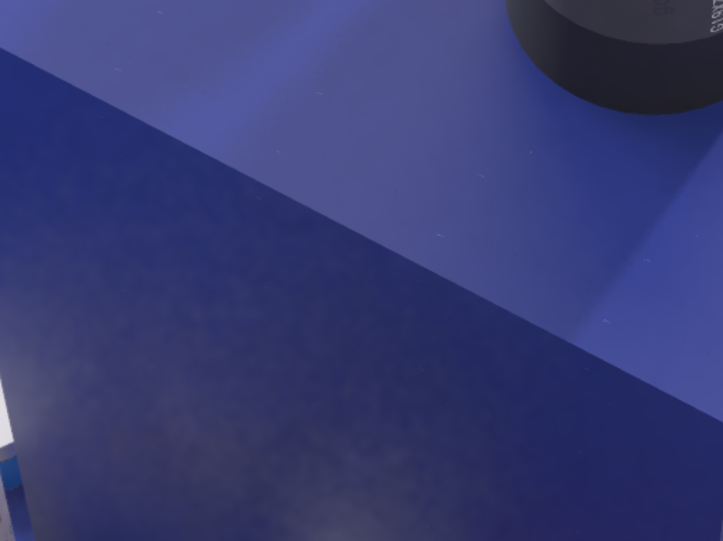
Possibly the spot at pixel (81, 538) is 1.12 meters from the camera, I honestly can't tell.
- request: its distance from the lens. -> 1.56 meters
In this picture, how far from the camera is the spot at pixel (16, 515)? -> 1.68 meters
